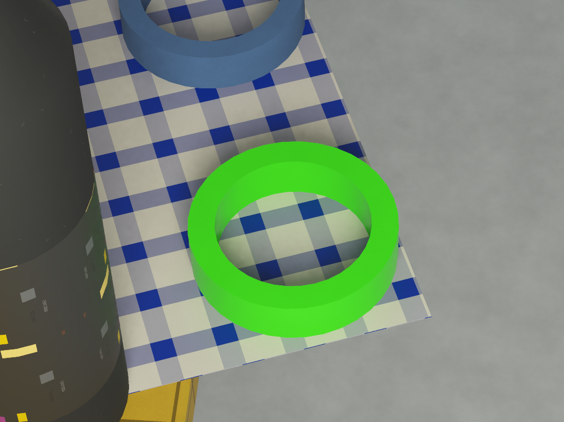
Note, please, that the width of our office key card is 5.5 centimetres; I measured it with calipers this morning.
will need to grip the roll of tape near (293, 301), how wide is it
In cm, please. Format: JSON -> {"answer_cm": 10.1}
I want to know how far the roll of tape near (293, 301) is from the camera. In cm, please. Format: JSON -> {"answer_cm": 90.5}
